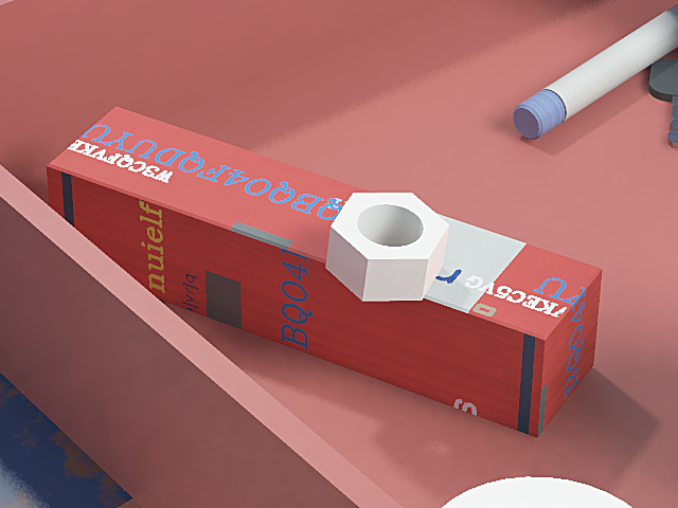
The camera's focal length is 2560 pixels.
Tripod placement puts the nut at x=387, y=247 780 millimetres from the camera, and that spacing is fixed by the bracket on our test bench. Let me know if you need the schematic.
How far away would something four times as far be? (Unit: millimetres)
3120 millimetres
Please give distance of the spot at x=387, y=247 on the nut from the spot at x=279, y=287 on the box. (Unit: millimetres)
54 millimetres
